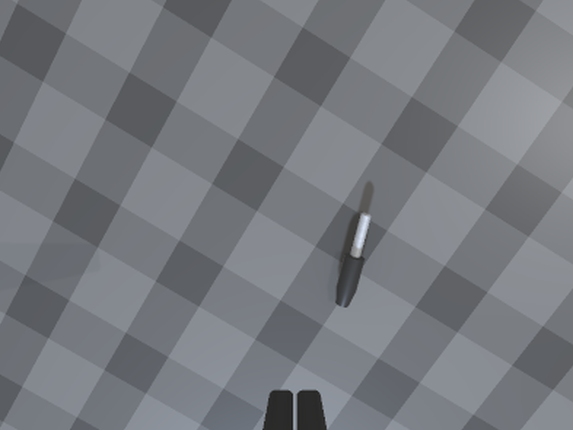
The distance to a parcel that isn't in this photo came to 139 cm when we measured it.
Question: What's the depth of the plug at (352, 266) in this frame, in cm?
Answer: 21.3 centimeters.

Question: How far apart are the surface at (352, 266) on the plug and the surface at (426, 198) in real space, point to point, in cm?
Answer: 3.9 centimeters.

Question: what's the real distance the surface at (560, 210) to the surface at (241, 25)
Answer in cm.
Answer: 14.1 centimeters.

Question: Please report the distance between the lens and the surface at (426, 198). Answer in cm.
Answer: 21.4 centimeters.

